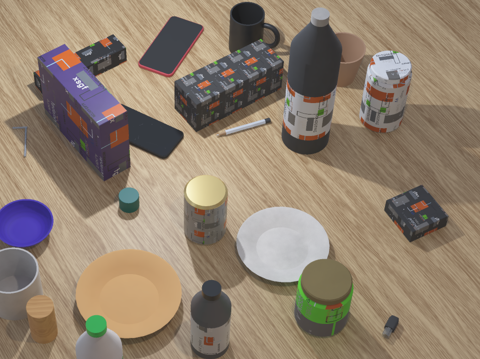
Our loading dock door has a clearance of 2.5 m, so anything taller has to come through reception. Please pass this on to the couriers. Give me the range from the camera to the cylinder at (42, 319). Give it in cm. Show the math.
Real size ≈ 4.2 cm
Edges: (29, 321), (55, 316)
Apparent size = √((55 - 29)² + (321 - 316)²) = 26 px
Focal length ≈ 1150 px
Distance = focal length × real size / apparent size = 1150 × 4.2 / 26 = 185.8 cm
